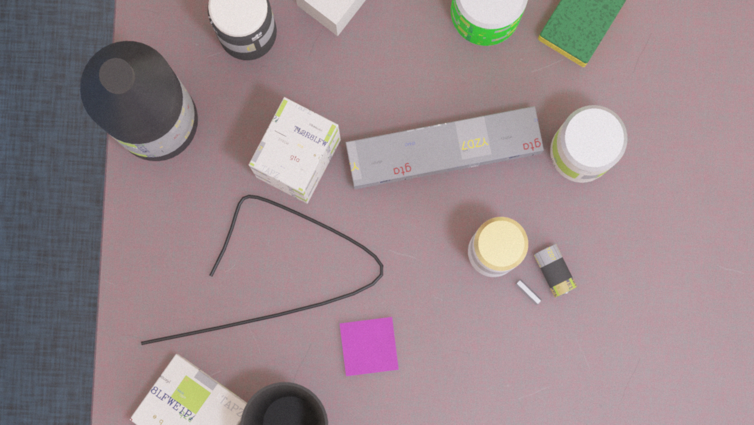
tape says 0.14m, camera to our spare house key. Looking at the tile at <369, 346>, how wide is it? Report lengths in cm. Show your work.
Depth ≈ 198.2 cm
Edges: (343, 349), (395, 343)
Span in the image = √((395 - 343)² + (349 - 343)²) = 52 px
Focal length ≈ 1910 px
Real span = depth × span in the image / focal length = 198.2 × 52 / 1910 = 5.4 cm
